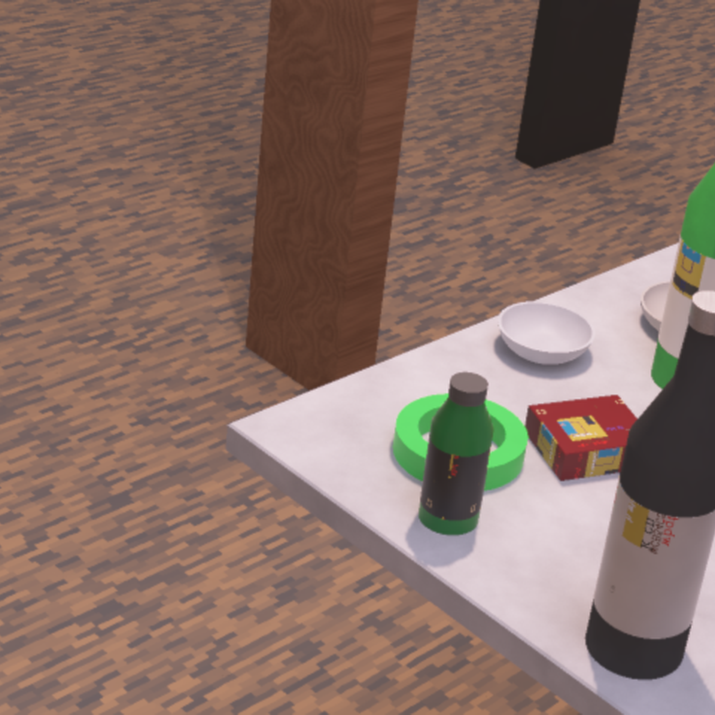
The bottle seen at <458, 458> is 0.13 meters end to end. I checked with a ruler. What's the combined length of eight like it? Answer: 1.04 meters
